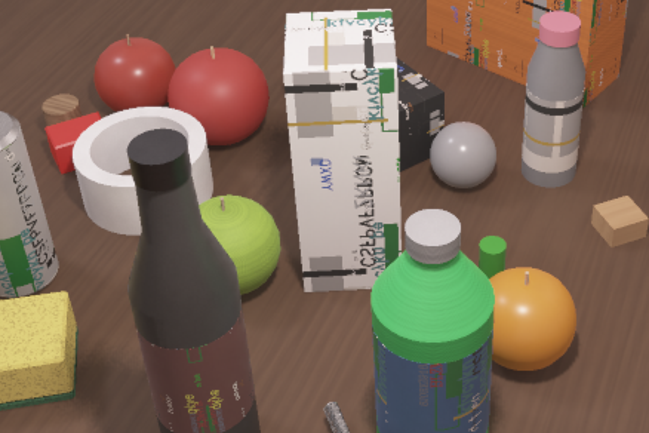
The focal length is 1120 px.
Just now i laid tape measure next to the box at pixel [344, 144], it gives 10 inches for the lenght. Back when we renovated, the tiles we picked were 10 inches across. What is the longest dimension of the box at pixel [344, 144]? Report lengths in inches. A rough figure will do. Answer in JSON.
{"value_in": 10}
